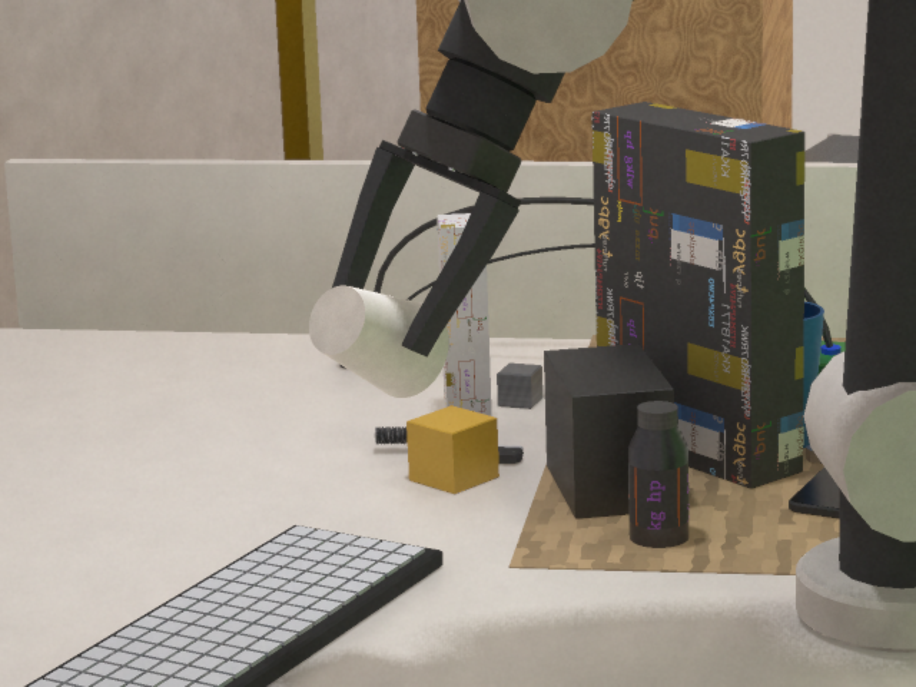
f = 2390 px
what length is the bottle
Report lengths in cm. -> 11
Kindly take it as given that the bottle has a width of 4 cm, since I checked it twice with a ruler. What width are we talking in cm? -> 4
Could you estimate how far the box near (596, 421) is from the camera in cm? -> 168
